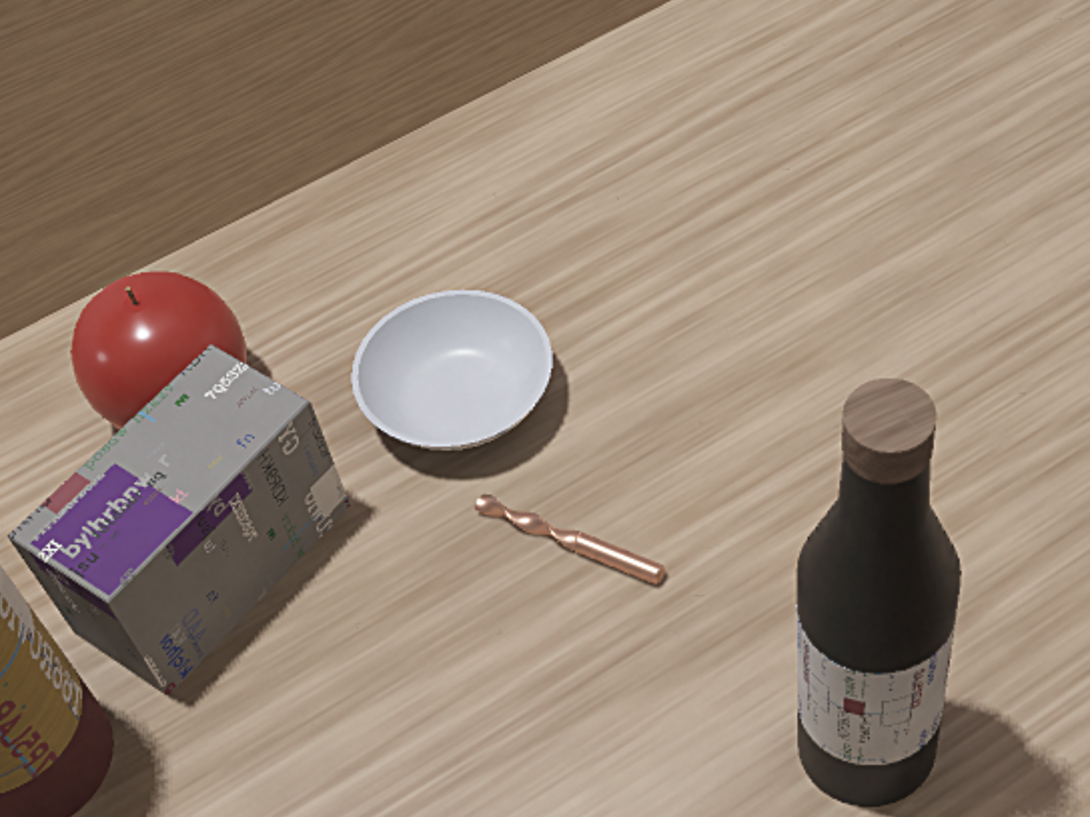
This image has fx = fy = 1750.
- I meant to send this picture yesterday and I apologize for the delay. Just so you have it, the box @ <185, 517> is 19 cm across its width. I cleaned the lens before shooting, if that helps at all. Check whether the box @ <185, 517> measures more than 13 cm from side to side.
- yes
